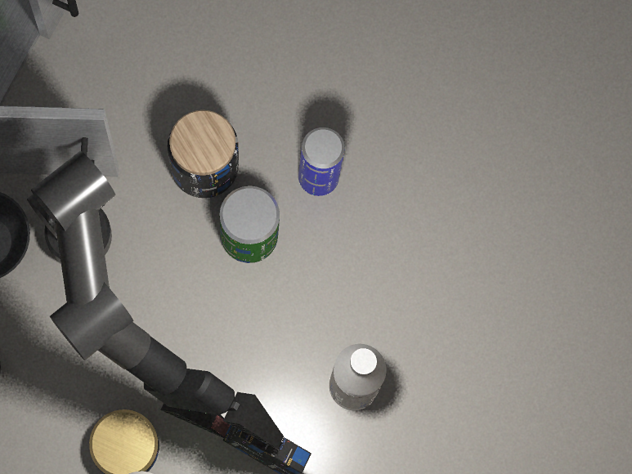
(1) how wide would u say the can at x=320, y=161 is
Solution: 0.05 m.
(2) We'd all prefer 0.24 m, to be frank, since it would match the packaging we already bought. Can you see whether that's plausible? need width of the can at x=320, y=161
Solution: 0.05 m.
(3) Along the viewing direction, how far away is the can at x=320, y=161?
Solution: 2.04 m.
